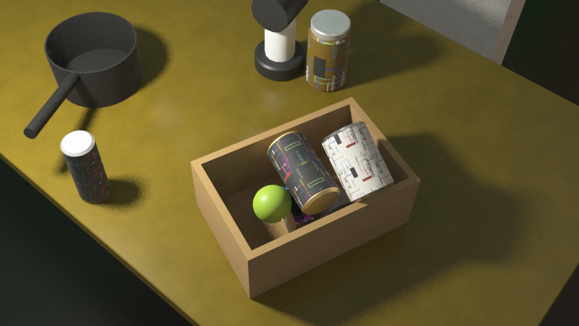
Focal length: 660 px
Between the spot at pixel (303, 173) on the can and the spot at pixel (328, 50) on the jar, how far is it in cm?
31.1cm.
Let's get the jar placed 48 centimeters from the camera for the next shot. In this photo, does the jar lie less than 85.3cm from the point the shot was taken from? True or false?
False.
